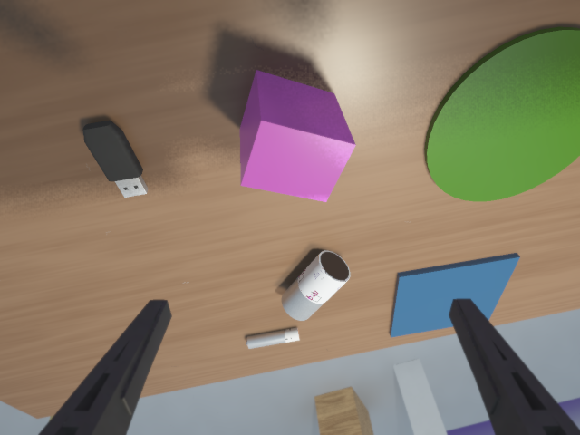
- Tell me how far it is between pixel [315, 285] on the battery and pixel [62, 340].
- Roughly 20.5 cm.
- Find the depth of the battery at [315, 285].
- Roughly 24.7 cm.
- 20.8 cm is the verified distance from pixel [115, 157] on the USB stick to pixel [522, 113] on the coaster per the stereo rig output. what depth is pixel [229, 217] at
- Roughly 22.8 cm.
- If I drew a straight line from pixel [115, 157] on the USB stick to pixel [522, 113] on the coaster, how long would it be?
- 20.8 cm.
